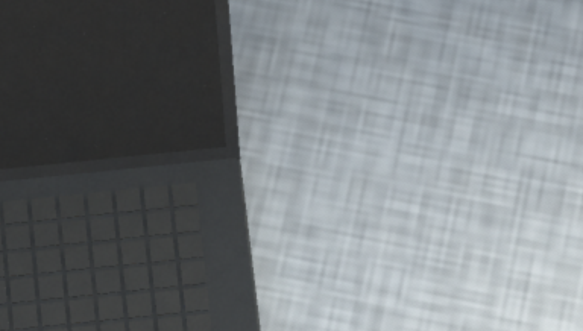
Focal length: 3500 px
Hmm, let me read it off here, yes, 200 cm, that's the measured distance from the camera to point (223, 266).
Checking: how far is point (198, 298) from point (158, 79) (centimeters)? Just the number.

13

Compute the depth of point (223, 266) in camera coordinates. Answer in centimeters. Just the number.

200

